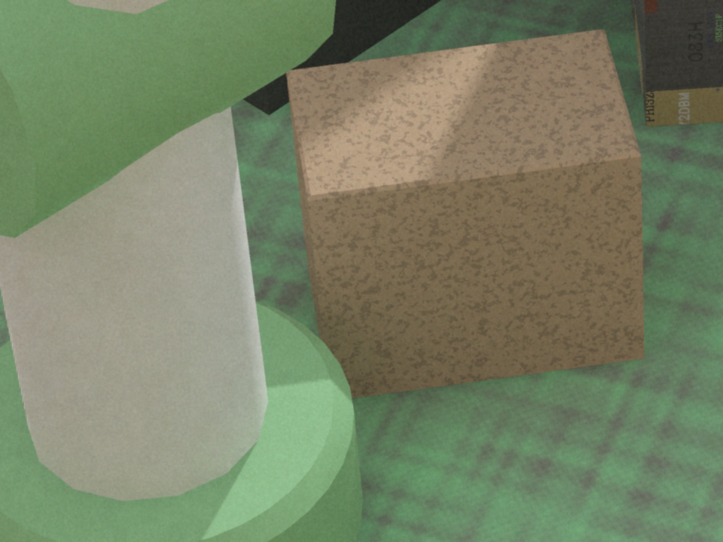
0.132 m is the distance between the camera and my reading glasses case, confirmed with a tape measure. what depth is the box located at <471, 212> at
It's about 0.7 m away.

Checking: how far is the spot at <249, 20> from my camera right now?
It's about 0.596 m away.

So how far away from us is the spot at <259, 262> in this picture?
0.771 m, roughly.

